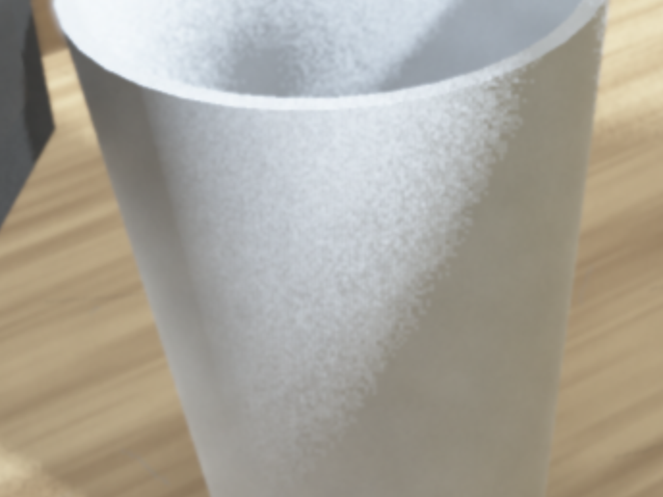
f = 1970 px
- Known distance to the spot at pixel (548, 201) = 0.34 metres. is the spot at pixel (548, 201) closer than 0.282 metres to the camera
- No
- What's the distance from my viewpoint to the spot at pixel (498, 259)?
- ~0.338 metres
